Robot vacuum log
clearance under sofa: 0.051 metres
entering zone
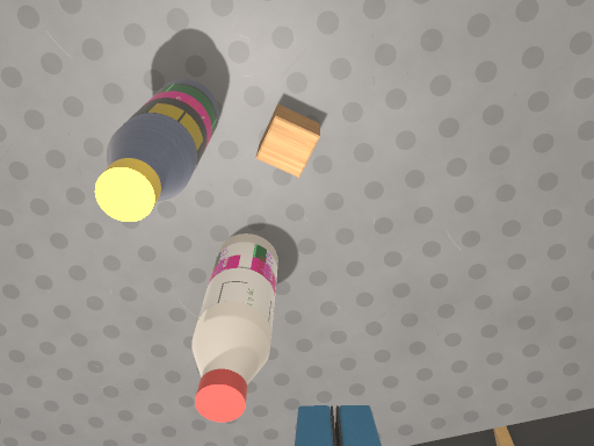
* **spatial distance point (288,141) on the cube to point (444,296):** 0.208 metres.
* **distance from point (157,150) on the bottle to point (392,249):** 0.239 metres.
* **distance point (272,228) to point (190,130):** 0.148 metres.
